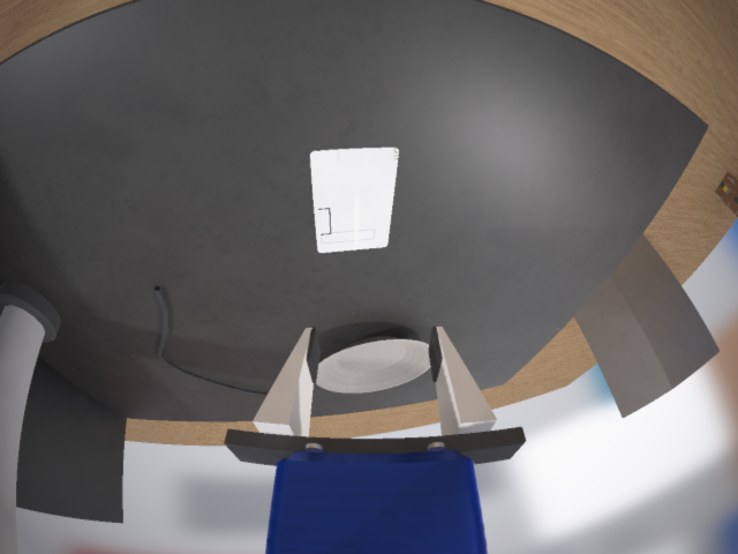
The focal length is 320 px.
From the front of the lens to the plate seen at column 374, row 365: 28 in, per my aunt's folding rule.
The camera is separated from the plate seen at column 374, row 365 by 28 in.
